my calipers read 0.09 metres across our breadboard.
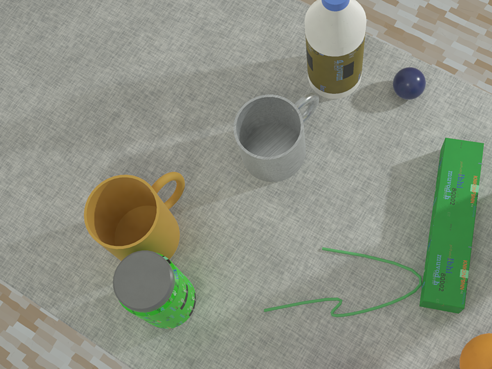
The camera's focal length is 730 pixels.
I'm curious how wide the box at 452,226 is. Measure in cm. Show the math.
Distance ≈ 82.0 cm
Edges: (430, 222), (473, 228)
Size in the image = √((473 − 430)² + (228 − 222)²) = 43 px
Physical size = distance × size in the image / focal length = 82.0 × 43 / 730 = 4.8 cm
